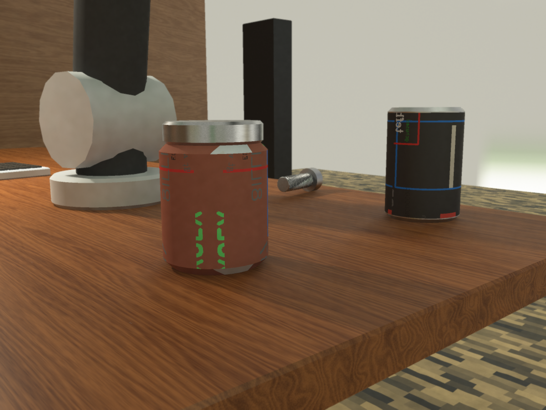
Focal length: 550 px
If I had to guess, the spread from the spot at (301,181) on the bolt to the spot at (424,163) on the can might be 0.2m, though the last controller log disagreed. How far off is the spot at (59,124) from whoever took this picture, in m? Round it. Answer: 0.62m
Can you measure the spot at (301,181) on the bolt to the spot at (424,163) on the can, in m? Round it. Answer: 0.22m
